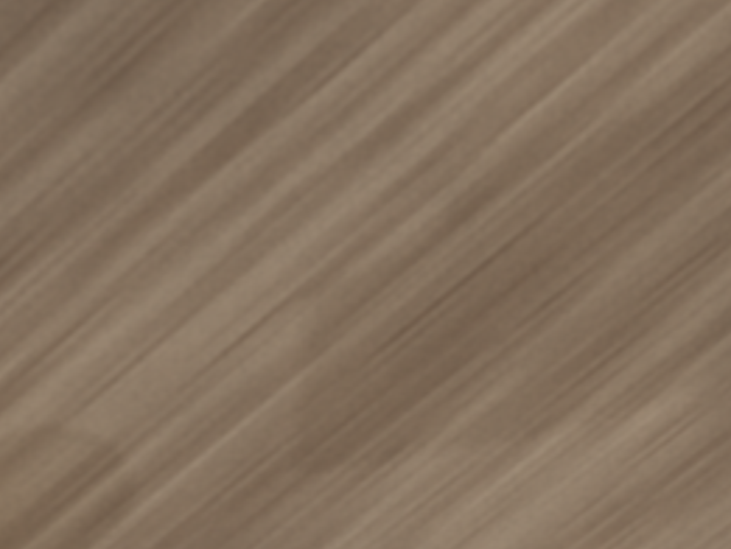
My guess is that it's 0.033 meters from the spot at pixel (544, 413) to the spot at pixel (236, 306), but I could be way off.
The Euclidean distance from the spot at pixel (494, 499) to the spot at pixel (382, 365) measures 0.022 meters.
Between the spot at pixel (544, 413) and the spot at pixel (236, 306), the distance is 0.035 meters.
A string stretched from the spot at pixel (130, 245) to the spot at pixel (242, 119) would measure 0.015 meters.
